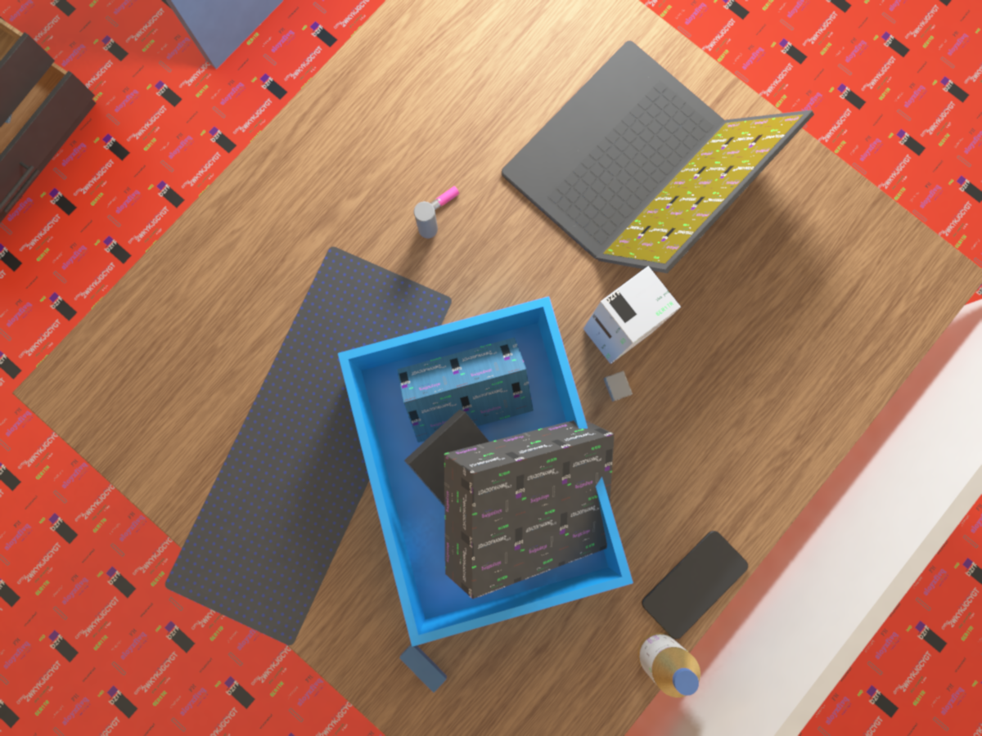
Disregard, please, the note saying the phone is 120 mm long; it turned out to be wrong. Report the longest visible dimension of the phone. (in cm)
about 15.5 cm
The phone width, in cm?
about 7.5 cm
